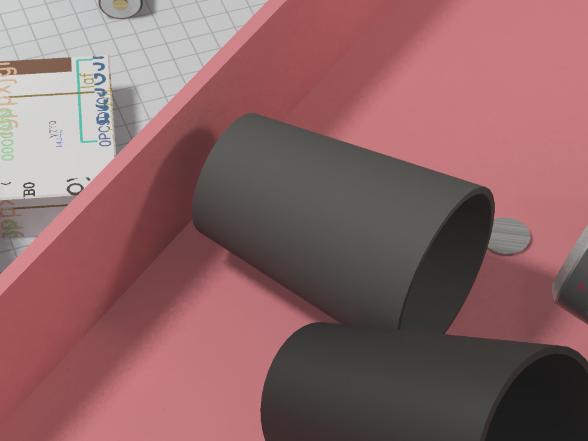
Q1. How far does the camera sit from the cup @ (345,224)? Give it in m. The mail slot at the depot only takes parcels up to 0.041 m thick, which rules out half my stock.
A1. 0.952

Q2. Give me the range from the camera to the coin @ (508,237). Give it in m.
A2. 1.038

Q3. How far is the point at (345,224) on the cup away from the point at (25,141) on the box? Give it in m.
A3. 0.171

